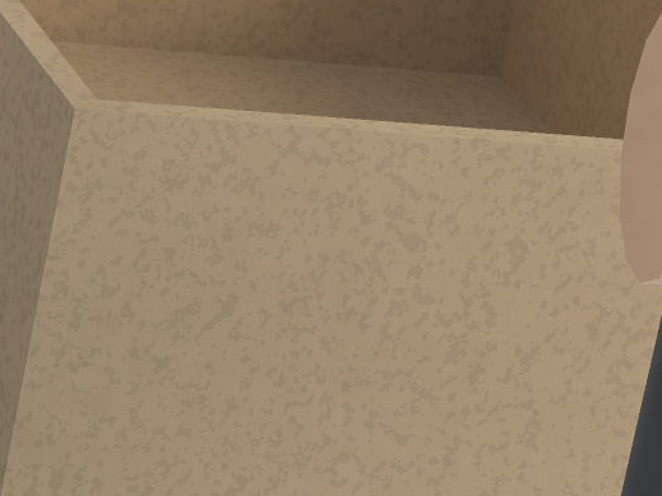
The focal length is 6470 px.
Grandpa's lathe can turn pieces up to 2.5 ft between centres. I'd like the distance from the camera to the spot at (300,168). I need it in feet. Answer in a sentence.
The spot at (300,168) has a depth from the camera of 5.8 ft.
